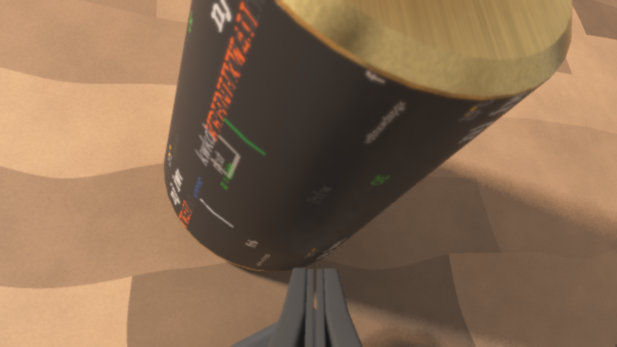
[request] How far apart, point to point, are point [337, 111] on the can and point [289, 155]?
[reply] 0.019 meters.
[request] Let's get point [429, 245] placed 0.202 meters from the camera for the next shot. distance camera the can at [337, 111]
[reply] 0.078 meters.
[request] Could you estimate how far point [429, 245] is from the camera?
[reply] 0.187 meters.
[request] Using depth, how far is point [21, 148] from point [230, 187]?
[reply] 0.083 meters.
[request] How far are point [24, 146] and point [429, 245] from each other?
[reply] 0.15 meters.
